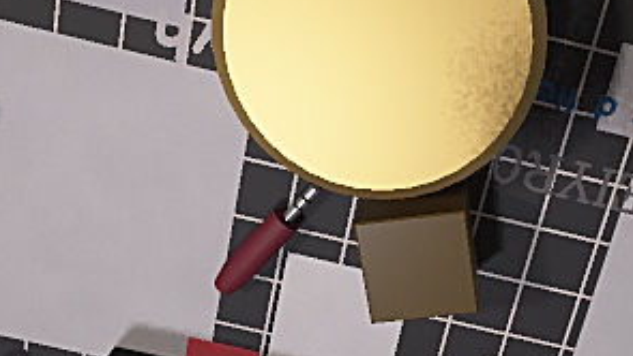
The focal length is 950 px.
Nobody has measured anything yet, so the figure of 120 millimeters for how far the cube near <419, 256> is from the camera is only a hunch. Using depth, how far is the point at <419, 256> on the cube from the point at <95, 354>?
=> Around 122 millimeters
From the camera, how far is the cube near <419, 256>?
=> Around 260 millimeters
